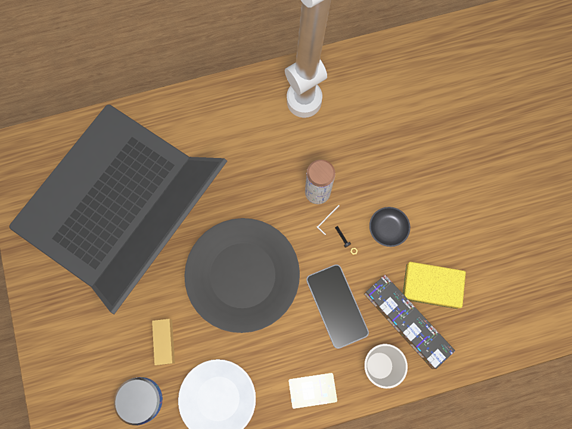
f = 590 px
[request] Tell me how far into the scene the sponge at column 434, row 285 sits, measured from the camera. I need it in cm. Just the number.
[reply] 114.8
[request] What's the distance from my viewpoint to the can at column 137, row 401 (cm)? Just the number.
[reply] 109.2
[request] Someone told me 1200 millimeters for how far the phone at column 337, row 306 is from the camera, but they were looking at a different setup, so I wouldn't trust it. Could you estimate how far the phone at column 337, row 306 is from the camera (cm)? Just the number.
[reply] 115.9
